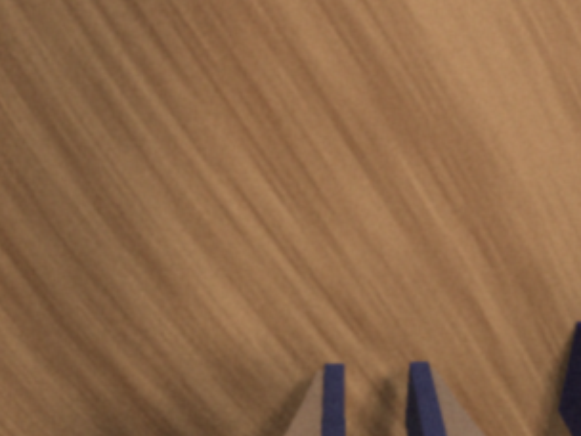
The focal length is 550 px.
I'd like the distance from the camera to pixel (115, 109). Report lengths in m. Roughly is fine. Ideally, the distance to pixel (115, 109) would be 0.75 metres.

Around 0.12 metres.

